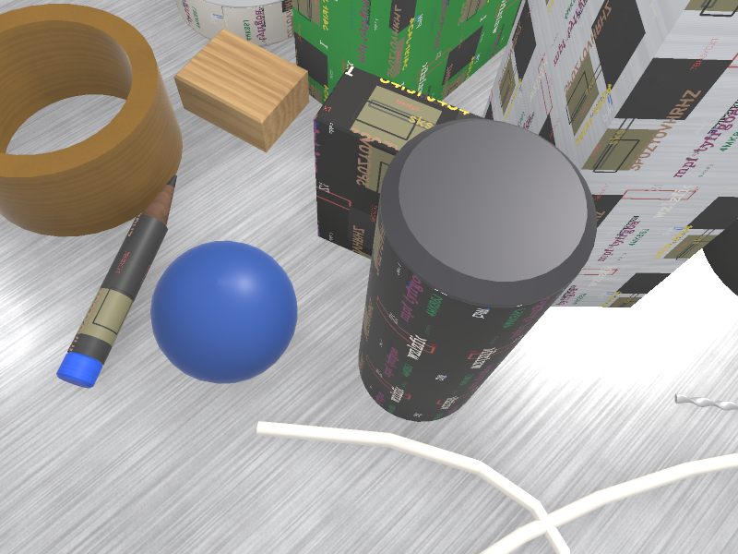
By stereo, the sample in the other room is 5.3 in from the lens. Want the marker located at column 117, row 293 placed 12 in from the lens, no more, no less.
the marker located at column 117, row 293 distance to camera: 9.9 in
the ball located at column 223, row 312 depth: 8.2 in
